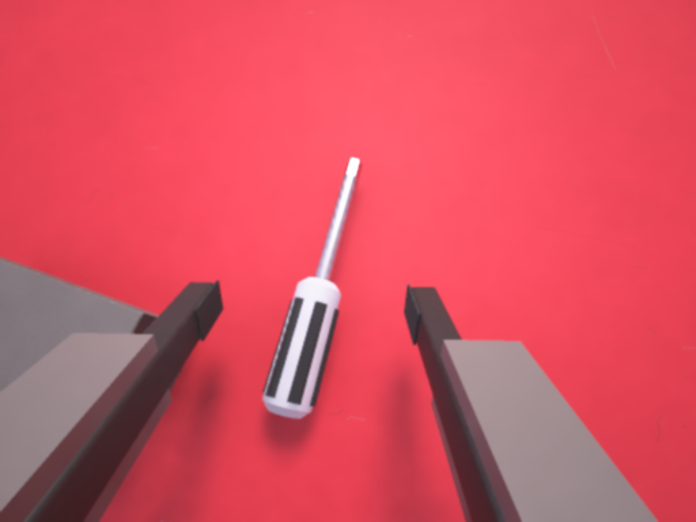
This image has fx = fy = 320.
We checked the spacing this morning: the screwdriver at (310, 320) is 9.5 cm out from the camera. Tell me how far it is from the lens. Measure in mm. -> 95
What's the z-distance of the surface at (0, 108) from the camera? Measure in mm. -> 144
